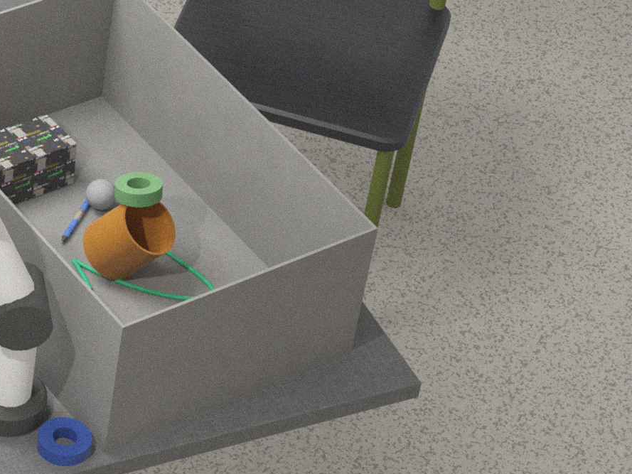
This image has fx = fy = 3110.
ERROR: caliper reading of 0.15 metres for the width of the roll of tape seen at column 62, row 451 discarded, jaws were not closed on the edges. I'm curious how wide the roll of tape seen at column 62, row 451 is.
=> 0.07 metres.
